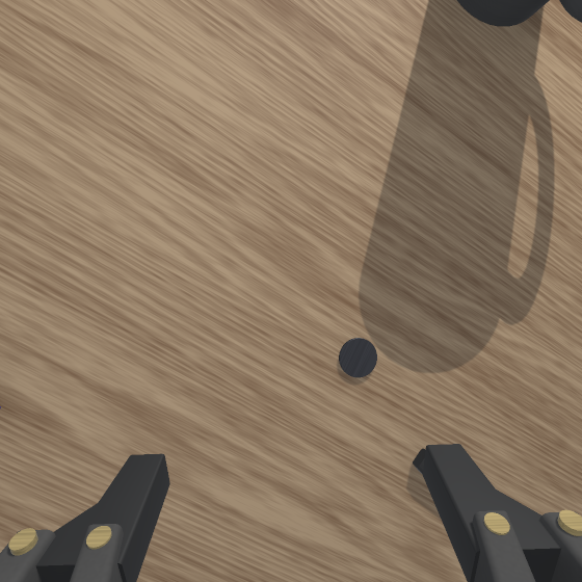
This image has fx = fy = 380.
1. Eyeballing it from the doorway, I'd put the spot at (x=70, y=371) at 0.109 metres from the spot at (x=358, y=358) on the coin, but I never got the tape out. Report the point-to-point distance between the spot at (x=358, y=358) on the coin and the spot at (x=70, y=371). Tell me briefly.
Looks like 0.137 metres.
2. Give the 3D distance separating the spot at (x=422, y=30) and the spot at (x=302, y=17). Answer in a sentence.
The distance is about 0.067 metres.
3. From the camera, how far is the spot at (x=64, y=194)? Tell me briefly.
Looks like 0.173 metres.
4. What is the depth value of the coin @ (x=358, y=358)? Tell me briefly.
Close to 0.199 metres.
